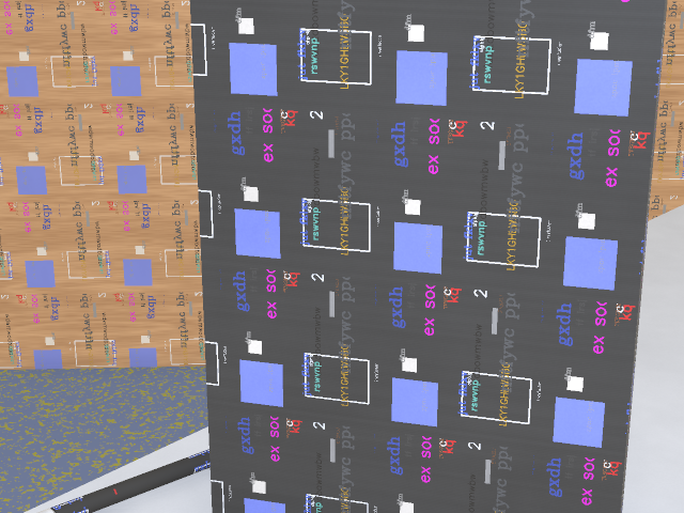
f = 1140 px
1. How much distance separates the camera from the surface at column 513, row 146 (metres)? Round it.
Approx. 0.37 m.
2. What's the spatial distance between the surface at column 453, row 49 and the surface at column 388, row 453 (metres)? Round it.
Approx. 0.15 m.
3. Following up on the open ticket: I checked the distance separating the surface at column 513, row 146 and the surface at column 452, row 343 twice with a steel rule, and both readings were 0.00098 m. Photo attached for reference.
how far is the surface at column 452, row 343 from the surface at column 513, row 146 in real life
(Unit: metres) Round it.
It looks closer to 0.07 m, so I'd double-check that 0.00098 m.
